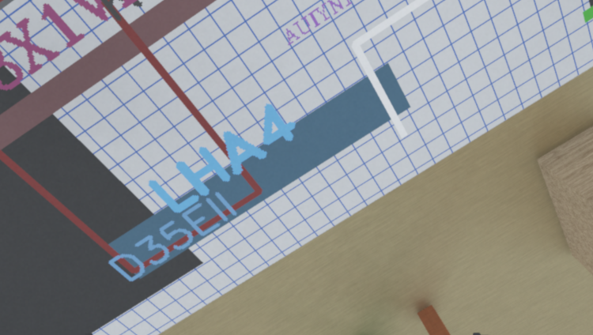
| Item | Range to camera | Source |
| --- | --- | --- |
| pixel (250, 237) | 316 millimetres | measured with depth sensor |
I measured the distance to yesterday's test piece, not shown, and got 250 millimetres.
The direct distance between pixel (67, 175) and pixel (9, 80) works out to 56 millimetres.
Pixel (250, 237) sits 316 millimetres from the camera.
